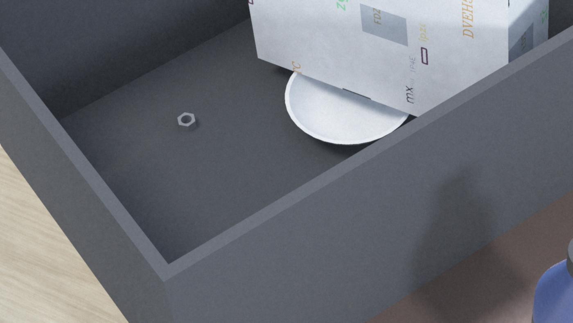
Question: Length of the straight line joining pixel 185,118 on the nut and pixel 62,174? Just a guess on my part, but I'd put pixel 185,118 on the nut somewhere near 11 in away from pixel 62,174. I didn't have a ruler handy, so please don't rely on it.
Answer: 8 in

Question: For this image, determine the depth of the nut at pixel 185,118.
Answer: 41 in

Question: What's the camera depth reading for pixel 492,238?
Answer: 37 in

